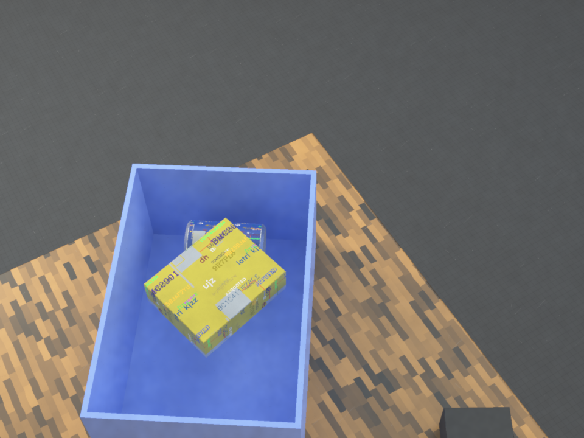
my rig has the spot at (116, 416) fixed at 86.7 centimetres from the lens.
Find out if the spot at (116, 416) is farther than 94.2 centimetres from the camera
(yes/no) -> no
